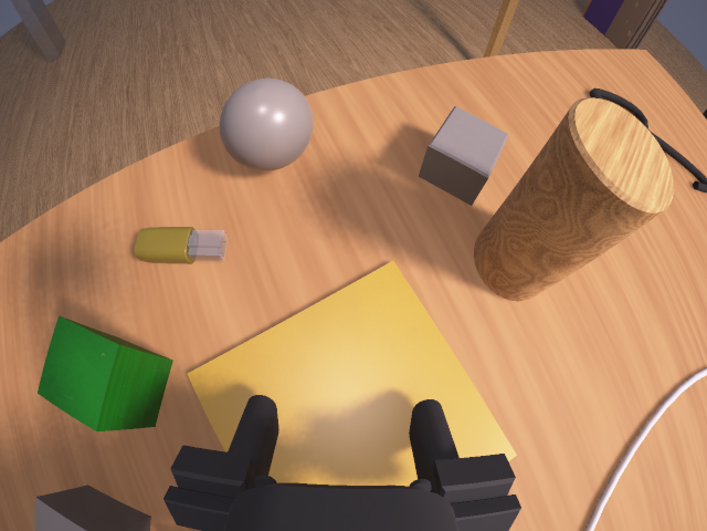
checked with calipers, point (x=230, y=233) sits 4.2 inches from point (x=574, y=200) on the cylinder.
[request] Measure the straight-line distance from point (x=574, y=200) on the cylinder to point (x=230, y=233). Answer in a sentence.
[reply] The segment joining point (x=574, y=200) on the cylinder and point (x=230, y=233) has a length of 4.2 inches.
